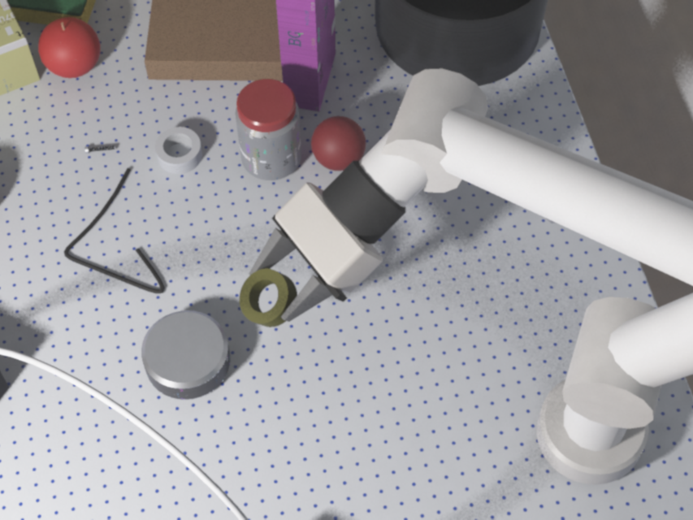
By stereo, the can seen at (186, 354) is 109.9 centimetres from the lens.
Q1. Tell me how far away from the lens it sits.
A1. It's 109.9 centimetres, as stated.

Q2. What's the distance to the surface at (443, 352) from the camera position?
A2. The depth is 113.3 centimetres.

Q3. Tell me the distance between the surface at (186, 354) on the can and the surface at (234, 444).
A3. I get 8.7 centimetres.

